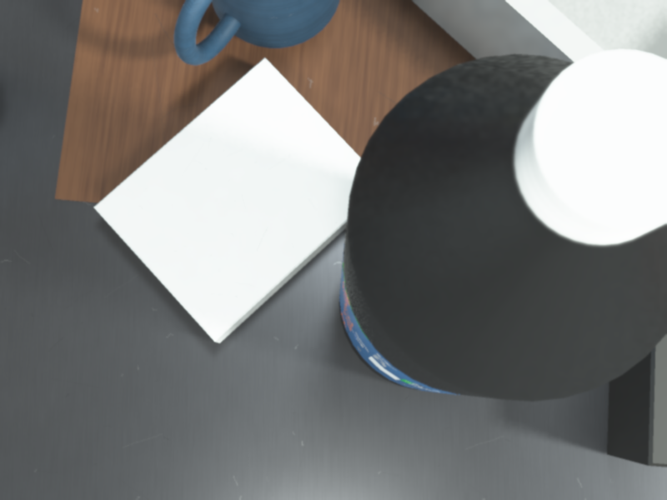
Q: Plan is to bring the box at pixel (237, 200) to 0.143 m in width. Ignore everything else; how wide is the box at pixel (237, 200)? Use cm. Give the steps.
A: Distance ≈ 43.9 cm
Endpoints: (156, 275), (326, 122)
Size in the image = √((326 - 156)² + (275 - 122)²) = 229 px
Focal length ≈ 890 px
Actual size = distance · size in the image / focal length = 43.9 · 229 / 890 = 11.3 cm
